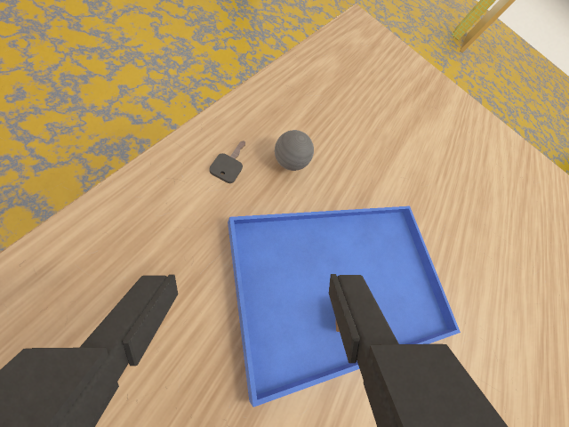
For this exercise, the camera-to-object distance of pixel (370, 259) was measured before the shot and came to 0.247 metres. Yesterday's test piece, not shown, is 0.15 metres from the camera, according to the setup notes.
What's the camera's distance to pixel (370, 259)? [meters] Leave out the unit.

0.247

